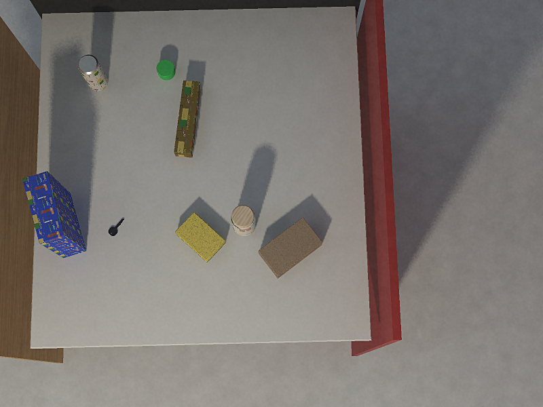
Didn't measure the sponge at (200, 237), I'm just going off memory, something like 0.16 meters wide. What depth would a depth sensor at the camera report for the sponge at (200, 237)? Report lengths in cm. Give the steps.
True span ≈ 7.2 cm
Opposite edges: (190, 247), (210, 226)
Apparent span = sqrt((210 - 190)^2 + (247 - 226)^2) = 29 px
Focal length ≈ 850 px
Depth = focal length * true span / apparent span = 850 * 7.2 / 29 = 211.0 cm
